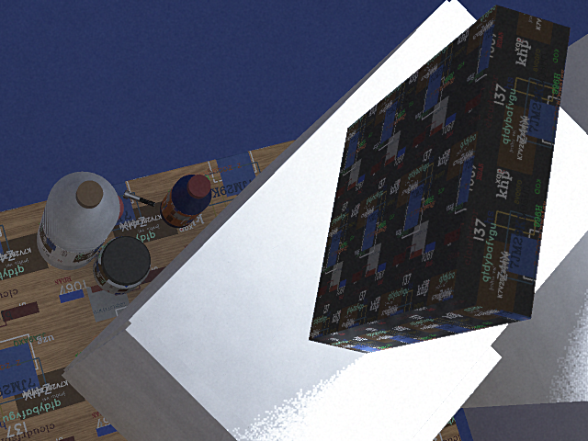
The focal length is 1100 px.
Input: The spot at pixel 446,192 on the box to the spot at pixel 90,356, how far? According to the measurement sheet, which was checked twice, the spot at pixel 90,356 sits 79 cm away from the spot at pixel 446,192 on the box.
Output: 79 cm.
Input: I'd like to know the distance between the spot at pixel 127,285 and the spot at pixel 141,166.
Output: ~108.6 cm.
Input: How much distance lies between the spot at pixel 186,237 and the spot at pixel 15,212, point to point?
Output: ~33.9 cm.
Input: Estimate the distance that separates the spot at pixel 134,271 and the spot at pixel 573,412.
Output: ~119.2 cm.
